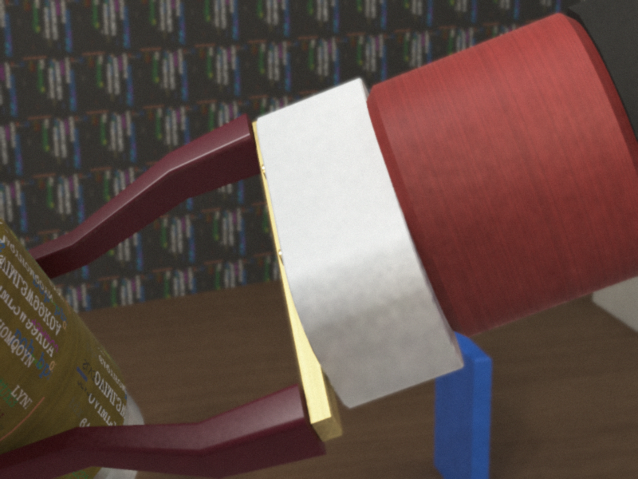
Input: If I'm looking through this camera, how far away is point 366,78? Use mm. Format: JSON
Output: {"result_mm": 3759}
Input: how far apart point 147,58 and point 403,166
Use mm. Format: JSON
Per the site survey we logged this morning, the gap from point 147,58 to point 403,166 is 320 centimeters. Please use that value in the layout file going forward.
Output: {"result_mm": 3200}
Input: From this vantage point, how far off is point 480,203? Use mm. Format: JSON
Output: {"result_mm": 286}
